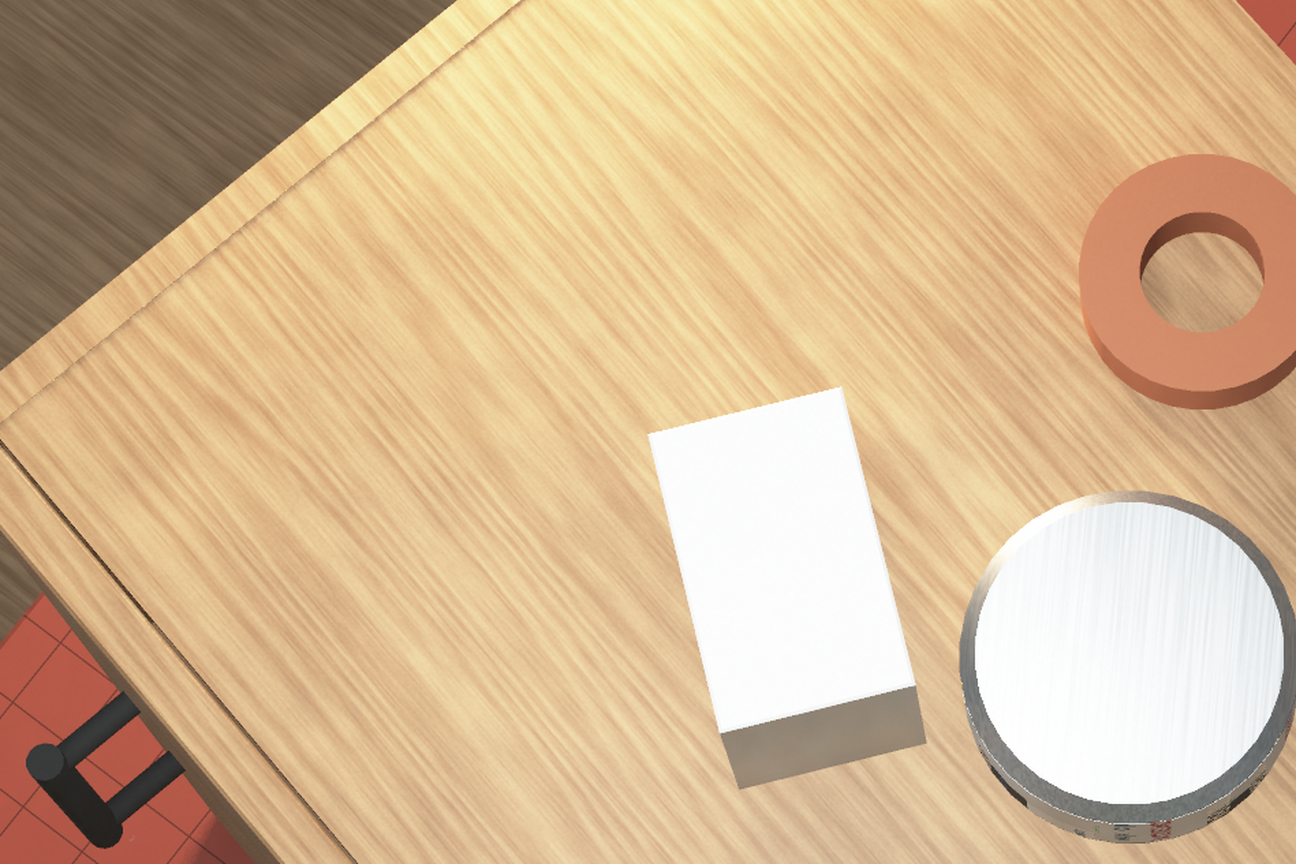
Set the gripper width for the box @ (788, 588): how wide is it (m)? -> About 0.05 m.
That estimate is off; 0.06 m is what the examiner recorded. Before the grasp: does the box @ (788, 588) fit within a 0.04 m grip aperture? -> no
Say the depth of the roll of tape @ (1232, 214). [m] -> 2.03 m from the camera.
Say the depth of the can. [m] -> That's 1.97 m.
